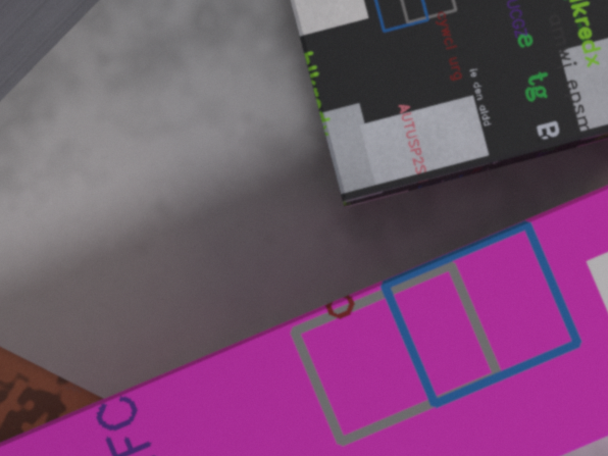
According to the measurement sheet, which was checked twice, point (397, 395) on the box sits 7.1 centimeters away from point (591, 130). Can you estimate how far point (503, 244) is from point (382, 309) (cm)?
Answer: I get 2.9 centimeters.
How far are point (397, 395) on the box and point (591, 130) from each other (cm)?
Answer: Straight line: 7.1 centimeters.
